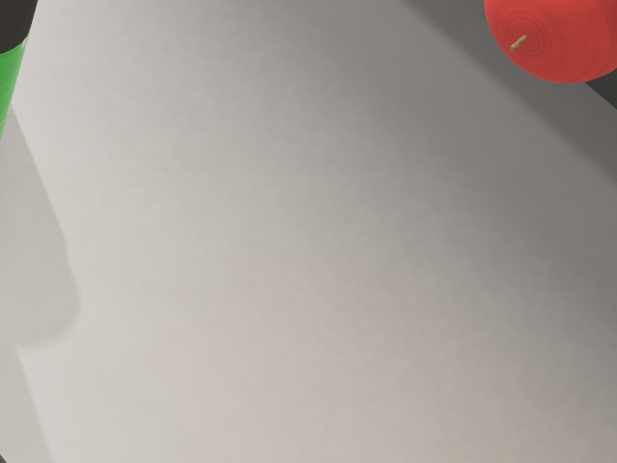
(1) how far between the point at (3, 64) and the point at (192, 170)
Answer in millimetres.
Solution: 243 mm.
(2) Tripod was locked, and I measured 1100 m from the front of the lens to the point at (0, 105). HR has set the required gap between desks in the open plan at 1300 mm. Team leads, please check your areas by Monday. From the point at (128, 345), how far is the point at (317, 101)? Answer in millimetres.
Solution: 300 mm.
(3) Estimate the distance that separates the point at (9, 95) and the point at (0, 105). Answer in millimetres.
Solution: 10 mm.
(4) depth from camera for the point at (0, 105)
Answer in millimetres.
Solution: Roughly 1116 mm. The 1100 m figure must have the wrong number or unit.
